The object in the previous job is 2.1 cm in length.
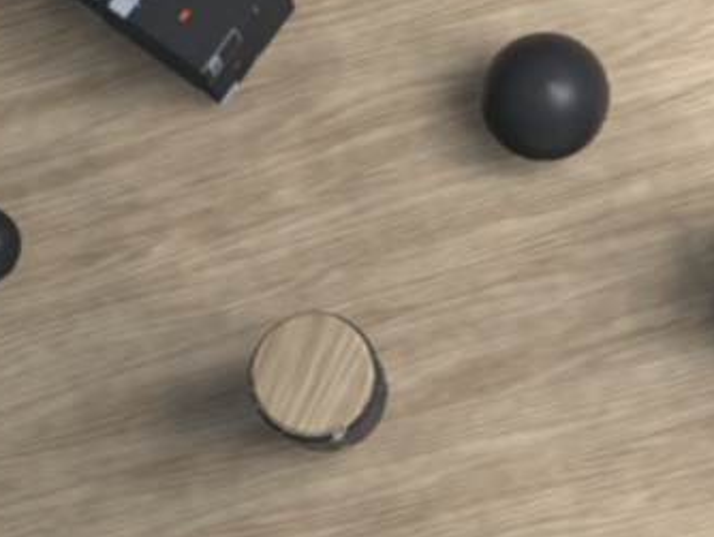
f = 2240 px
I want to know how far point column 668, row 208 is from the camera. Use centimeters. 117 centimetres
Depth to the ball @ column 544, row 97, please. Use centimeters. 111.4 centimetres
